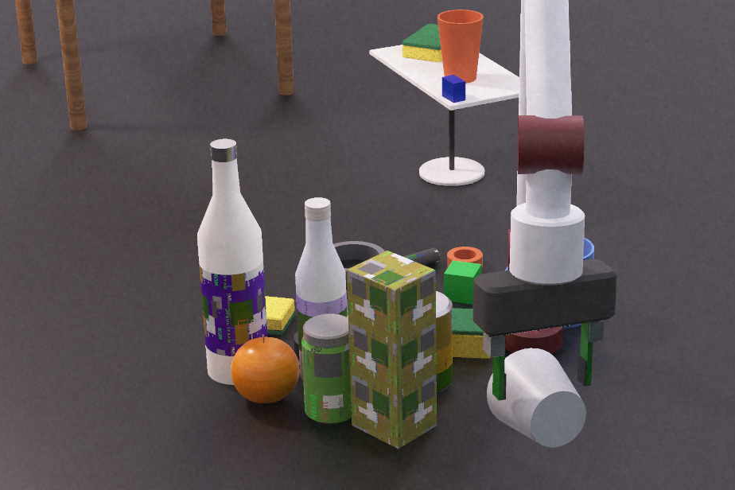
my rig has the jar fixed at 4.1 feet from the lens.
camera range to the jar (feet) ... 4.1
